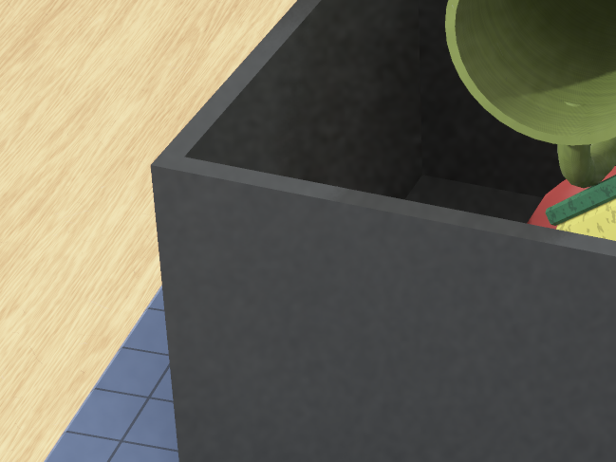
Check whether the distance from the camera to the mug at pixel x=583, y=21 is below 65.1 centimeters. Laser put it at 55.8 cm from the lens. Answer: yep
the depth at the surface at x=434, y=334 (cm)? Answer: 51.5 centimeters
